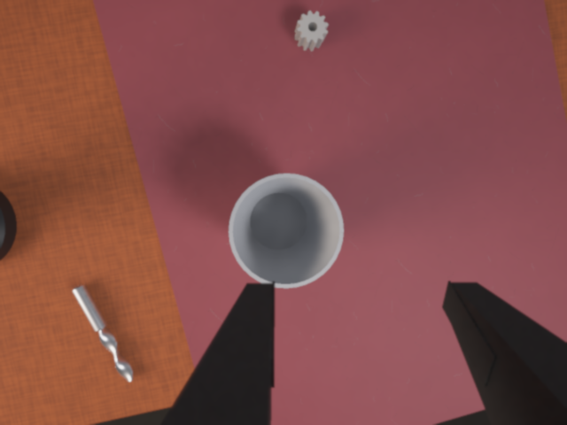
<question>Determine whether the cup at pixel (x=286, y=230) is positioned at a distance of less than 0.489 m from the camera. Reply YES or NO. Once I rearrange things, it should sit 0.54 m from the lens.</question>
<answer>YES.</answer>
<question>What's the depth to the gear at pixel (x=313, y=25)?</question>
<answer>Somewhere near 0.382 m.</answer>
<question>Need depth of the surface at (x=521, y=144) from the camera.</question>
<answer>About 0.424 m from the camera.</answer>
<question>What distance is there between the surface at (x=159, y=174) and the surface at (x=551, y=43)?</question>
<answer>~0.416 m</answer>
